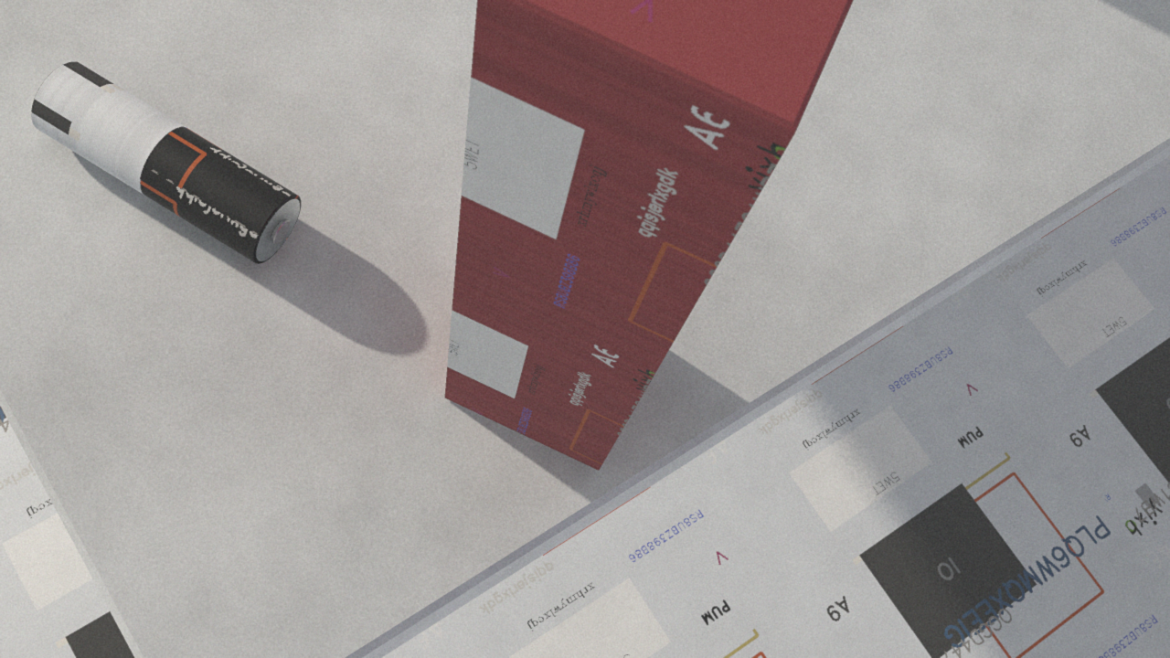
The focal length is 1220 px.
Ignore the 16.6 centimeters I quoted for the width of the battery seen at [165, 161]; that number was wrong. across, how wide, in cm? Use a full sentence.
The true width of the battery seen at [165, 161] is 2 centimeters.

